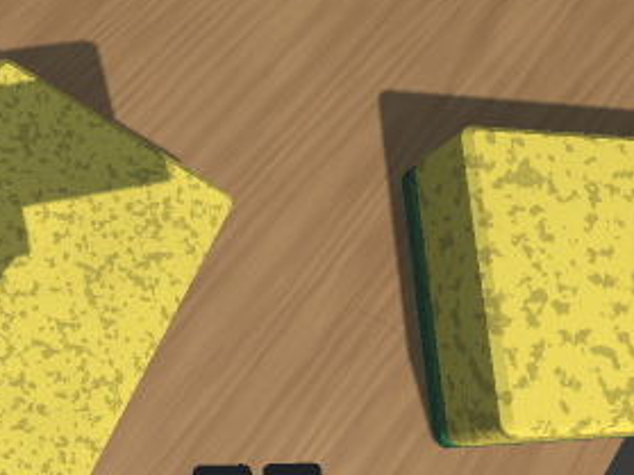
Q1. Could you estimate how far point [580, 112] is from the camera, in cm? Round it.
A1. about 28 centimetres

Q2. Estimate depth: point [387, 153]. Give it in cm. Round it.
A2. about 25 centimetres

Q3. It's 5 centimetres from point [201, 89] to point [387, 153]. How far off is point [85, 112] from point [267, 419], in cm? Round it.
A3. about 8 centimetres

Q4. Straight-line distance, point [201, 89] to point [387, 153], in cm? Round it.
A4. 5 centimetres

